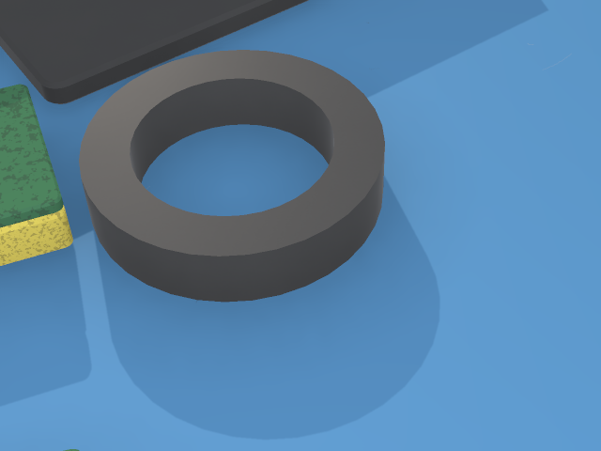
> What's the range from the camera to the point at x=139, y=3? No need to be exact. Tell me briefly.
Roughly 48 cm from the viewpoint.
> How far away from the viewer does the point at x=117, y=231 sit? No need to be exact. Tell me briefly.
Approximately 37 cm.
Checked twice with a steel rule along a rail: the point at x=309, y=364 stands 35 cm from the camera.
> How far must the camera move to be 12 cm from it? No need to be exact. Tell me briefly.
That comes to 23 cm.
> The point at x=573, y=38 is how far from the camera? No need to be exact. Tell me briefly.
Depth: 47 cm.
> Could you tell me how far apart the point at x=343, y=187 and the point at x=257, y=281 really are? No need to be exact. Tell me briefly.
5 cm
